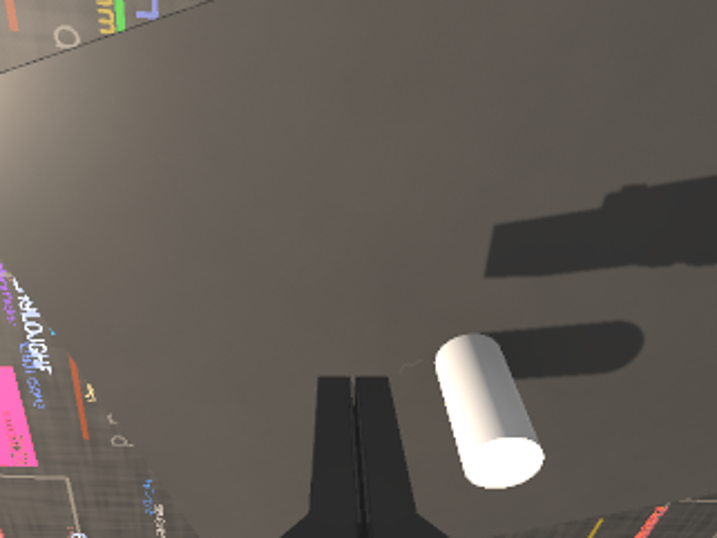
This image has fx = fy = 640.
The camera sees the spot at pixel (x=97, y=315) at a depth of 209mm.
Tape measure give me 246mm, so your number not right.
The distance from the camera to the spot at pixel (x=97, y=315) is 246mm.
